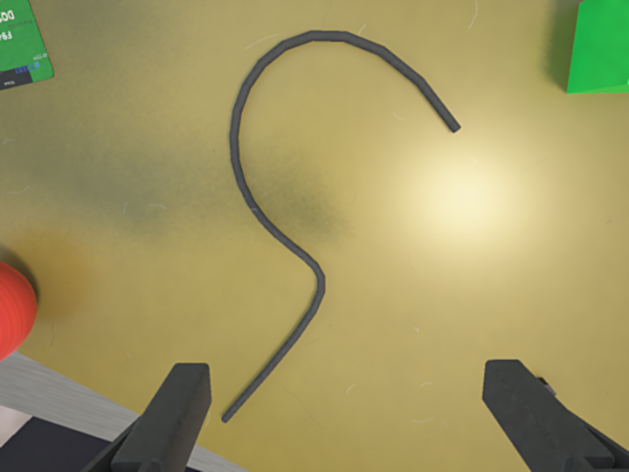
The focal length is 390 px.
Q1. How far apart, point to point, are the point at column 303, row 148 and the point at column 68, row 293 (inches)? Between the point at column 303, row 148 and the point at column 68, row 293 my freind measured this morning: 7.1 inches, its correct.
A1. 7.1 inches

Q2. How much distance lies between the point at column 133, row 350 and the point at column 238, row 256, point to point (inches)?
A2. 4 inches

